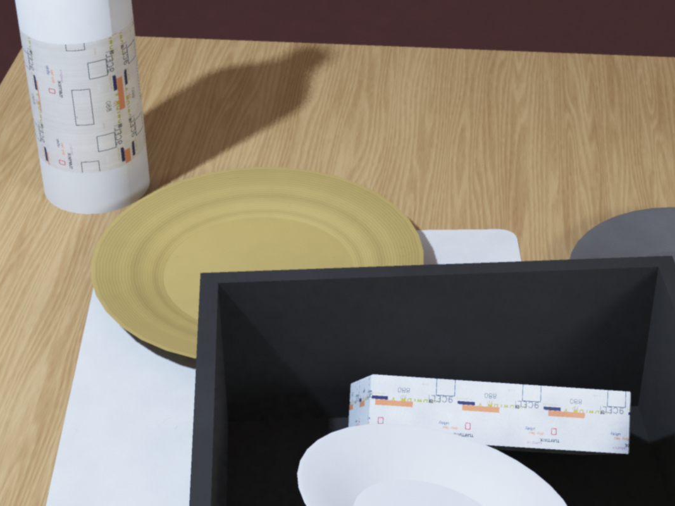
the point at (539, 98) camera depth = 133.9cm
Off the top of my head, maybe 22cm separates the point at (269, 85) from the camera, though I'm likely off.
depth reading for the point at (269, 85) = 136.5cm
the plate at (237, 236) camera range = 115.8cm
